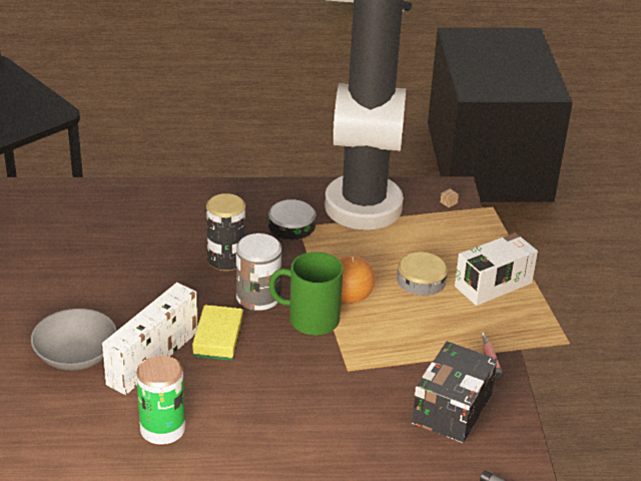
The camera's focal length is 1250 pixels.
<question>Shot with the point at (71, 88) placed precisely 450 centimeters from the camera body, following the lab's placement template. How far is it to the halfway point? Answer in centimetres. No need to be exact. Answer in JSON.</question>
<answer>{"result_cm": 225}</answer>
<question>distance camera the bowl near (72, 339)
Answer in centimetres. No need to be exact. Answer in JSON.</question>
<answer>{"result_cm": 212}</answer>
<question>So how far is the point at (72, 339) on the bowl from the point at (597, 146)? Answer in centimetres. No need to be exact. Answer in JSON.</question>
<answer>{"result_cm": 263}</answer>
